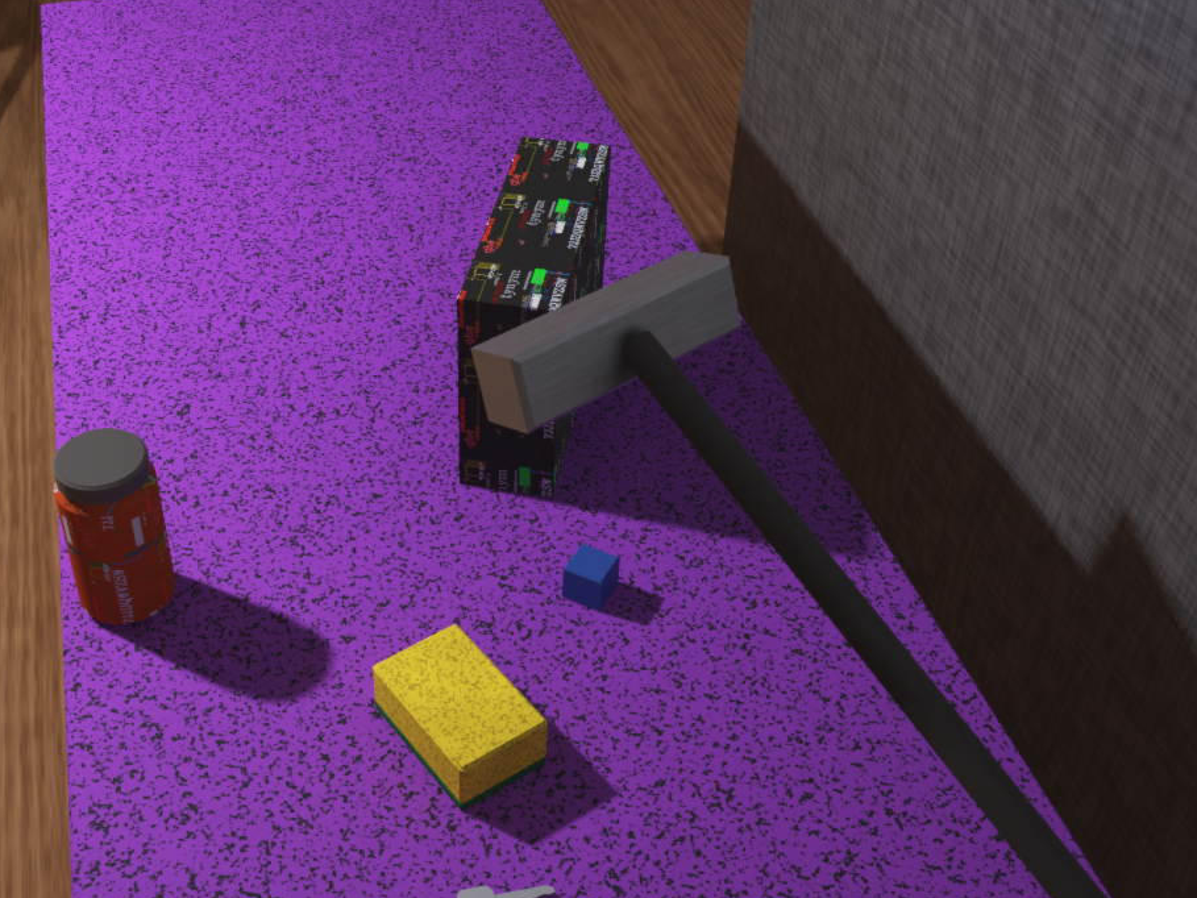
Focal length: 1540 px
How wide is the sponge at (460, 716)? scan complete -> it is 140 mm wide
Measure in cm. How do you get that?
True size ~ 14.0 cm (as stated)
There's nothing to calculate: the width is 14.0 cm.
